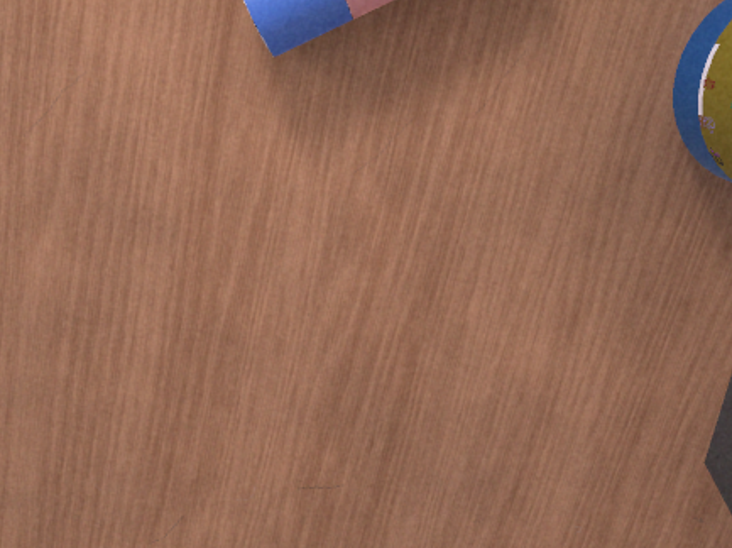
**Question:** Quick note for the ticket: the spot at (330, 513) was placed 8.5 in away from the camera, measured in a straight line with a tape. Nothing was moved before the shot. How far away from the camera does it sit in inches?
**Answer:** 8.5 in.

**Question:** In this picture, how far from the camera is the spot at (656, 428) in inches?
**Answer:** About 8.4 in.

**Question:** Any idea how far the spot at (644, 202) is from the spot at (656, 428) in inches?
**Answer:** About 2.4 in.

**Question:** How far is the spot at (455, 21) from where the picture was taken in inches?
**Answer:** About 7 in.

